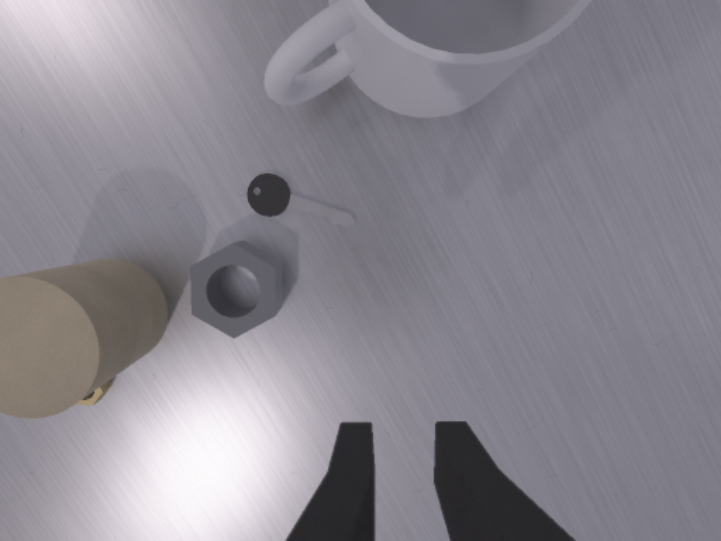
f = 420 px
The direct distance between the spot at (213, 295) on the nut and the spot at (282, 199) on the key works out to 6 cm.
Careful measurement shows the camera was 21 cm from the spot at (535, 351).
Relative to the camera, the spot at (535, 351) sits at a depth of 21 cm.
